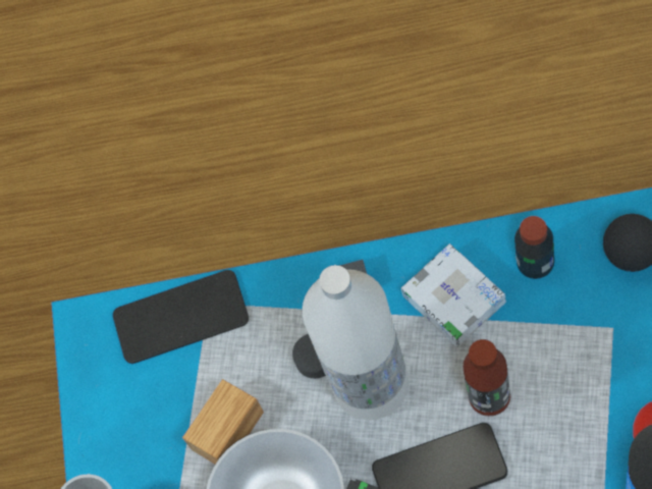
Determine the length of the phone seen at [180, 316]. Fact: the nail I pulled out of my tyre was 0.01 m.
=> 0.15 m or so.
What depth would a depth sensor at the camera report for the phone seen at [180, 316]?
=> It's 2 m away.
